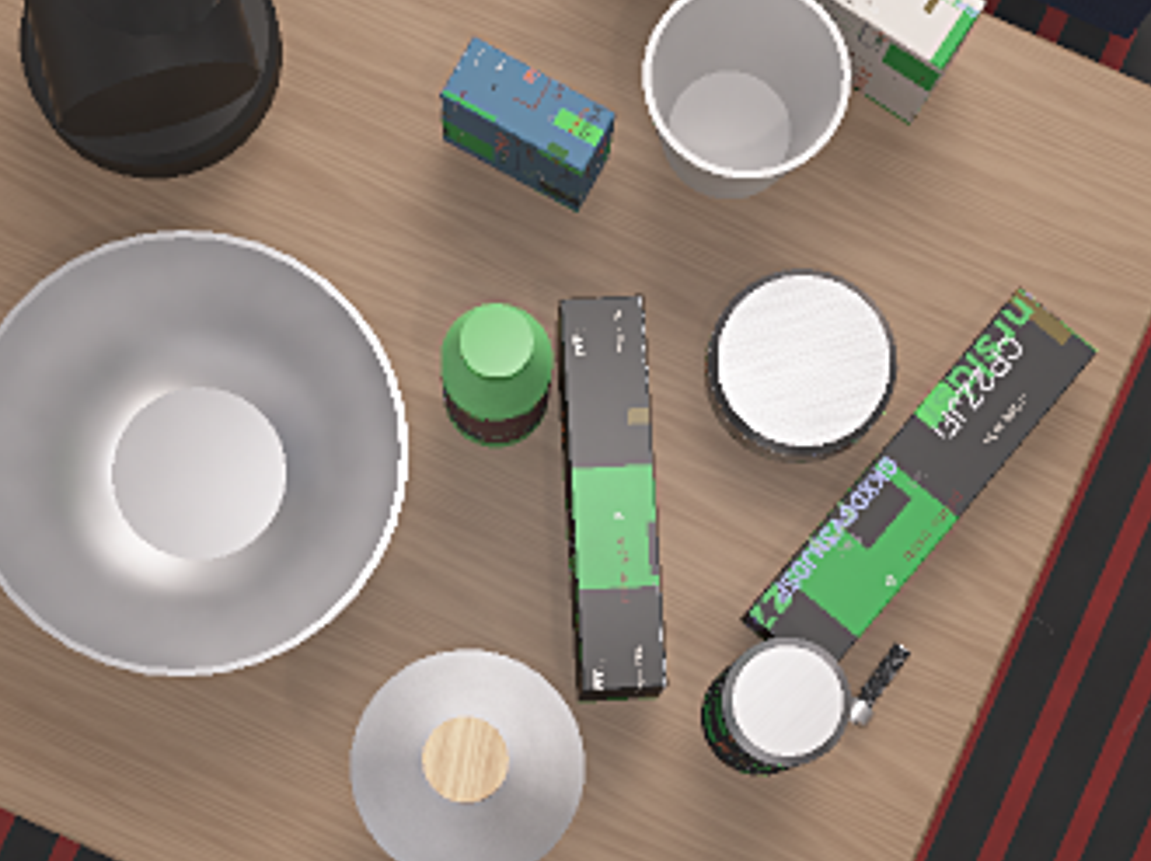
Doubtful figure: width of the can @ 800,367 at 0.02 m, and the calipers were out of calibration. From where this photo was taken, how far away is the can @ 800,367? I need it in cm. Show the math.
Physical size ≈ 8.4 cm
Edge pixels: (706, 366), (894, 366)
Size in the image = 894 - 706 = 188 px
Focal length ≈ 2980 px
Distance from the camera = focal length * physical size / size in the image = 2980 * 8.4 / 188 = 133.1 cm
